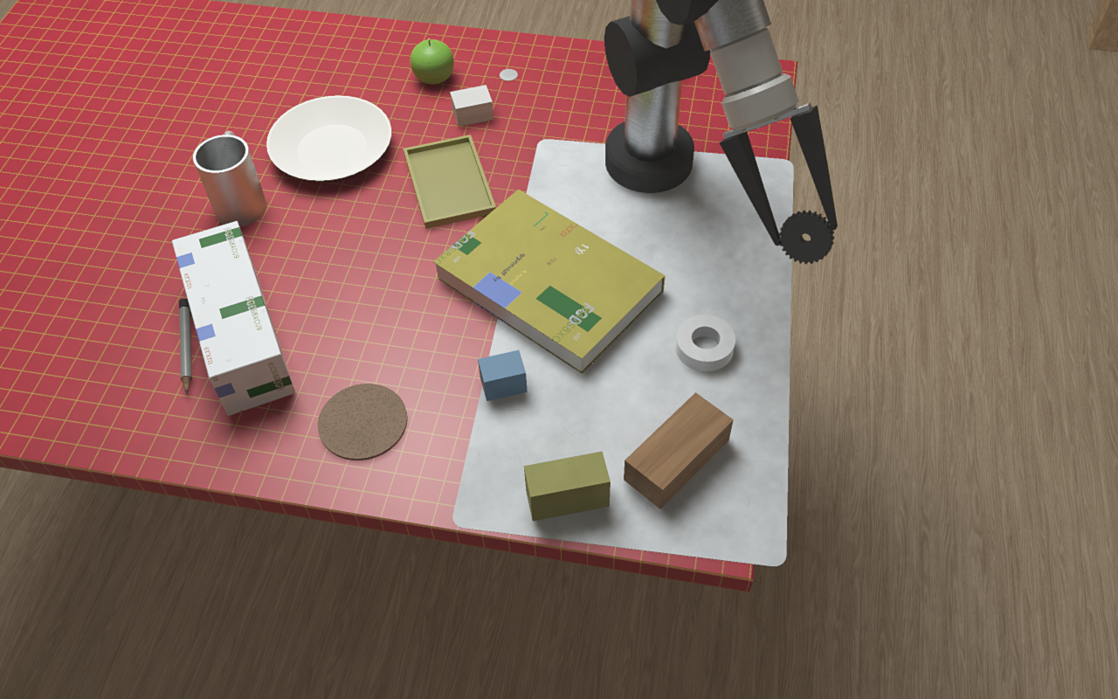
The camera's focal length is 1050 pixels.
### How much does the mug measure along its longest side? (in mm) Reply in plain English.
Approximately 112 mm.

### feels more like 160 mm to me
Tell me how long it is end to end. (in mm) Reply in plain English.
Probably 112 mm.

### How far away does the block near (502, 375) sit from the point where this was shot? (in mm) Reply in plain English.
1128 mm from the camera.

